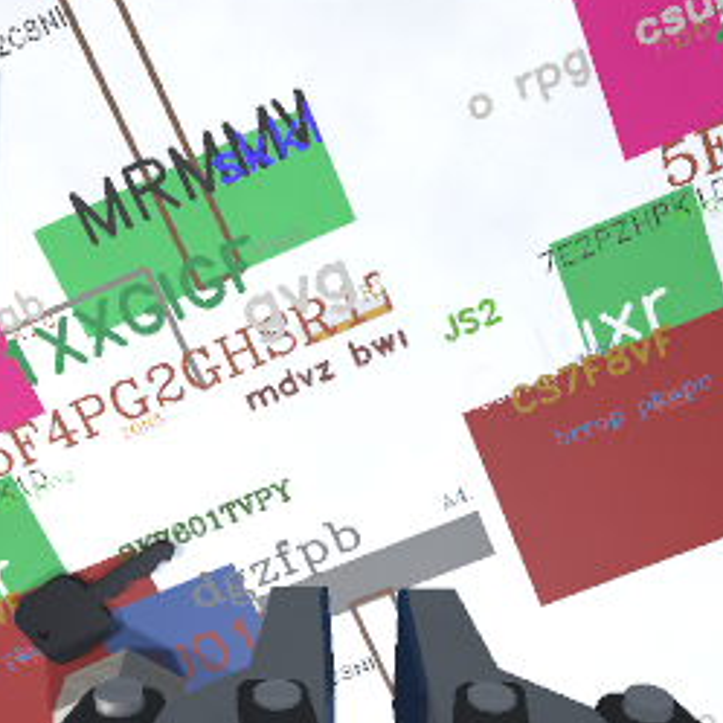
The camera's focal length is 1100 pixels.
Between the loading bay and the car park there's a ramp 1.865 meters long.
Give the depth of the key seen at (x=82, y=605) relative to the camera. The key seen at (x=82, y=605) sits about 0.327 meters away.
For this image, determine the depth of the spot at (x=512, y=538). Depth: 0.333 meters.
